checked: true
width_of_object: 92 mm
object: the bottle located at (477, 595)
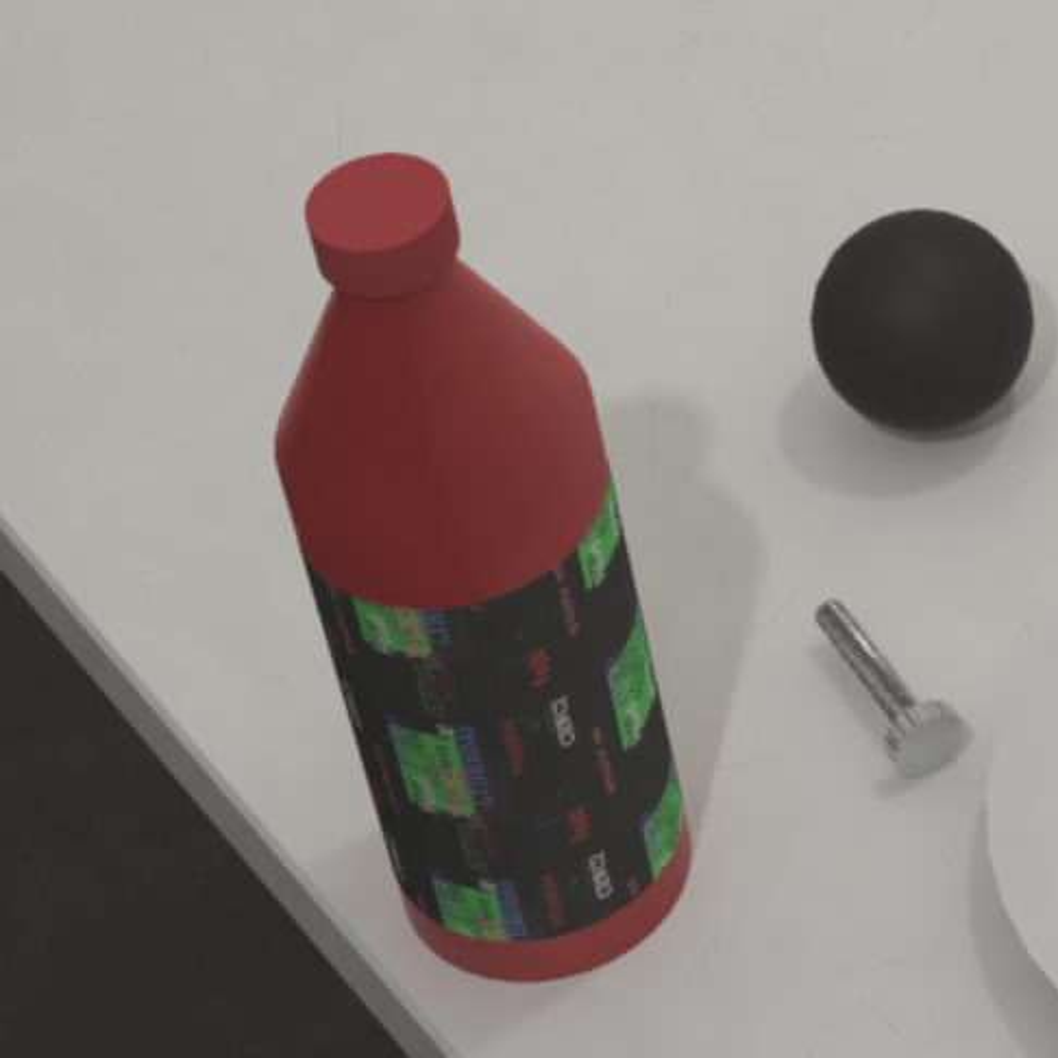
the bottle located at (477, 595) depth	1330 mm.
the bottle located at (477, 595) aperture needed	92 mm.
